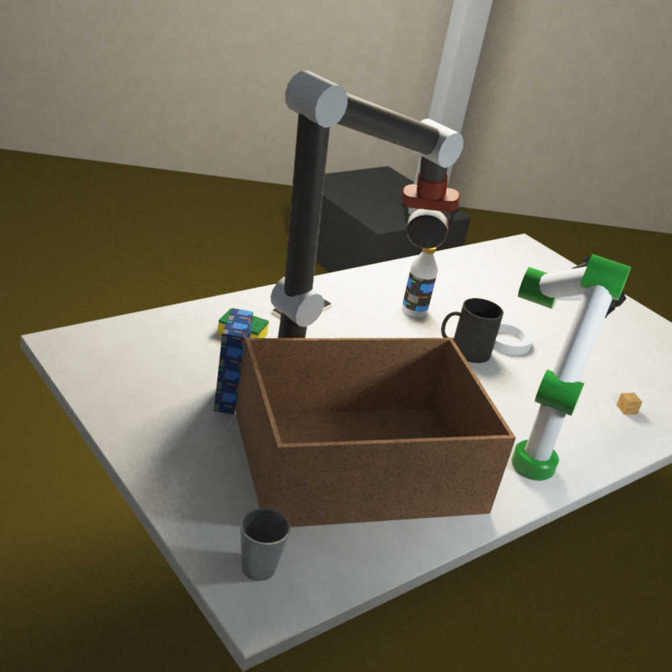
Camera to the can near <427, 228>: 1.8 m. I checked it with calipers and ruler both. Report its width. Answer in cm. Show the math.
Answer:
Distance = 180.0 cm (your figure)
Opposite edges: (407, 227), (447, 231)
Size in pixels = sqrt((447 - 407)^2 + (231 - 227)^2) = 40 px
Focal length: about 880 px
Actual size = distance * size in pixels / focal length = 180.0 * 40 / 880 = 8.2 cm
